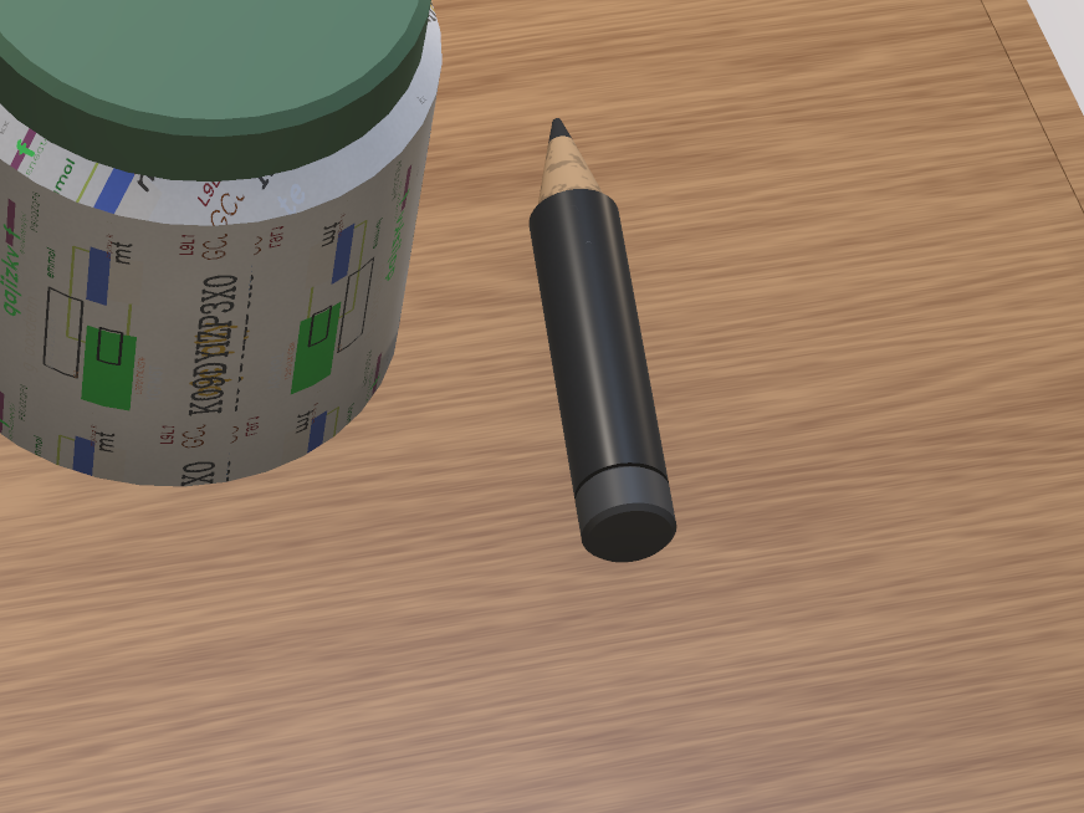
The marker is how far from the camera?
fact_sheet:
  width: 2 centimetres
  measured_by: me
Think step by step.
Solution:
Real span ≈ 2.0 cm (as stated)
Edge pixels: (550, 347), (641, 332)
Span in pixels = √((641 − 550)² + (347 − 332)²) = 92 px
Focal length ≈ 4390 px
Distance from the camera = focal length × real span / span in pixels = 4390 × 2.0 / 92 = 95.4 cm
